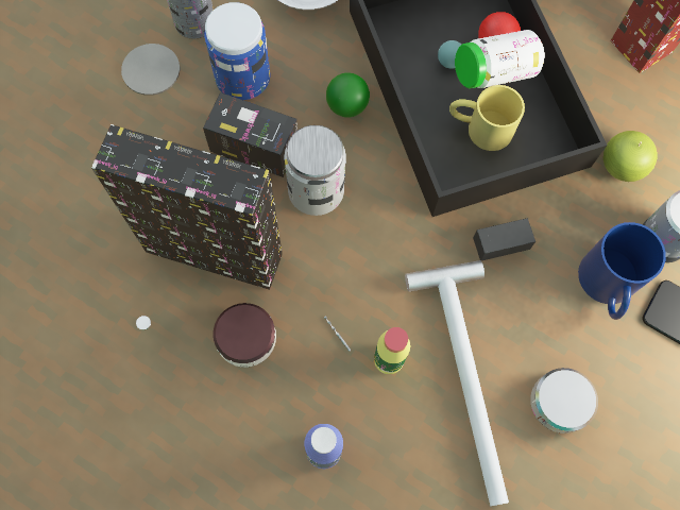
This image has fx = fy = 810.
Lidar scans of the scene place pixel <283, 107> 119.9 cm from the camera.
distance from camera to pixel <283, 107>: 119.9 cm
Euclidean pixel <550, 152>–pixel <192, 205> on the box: 56.4 cm
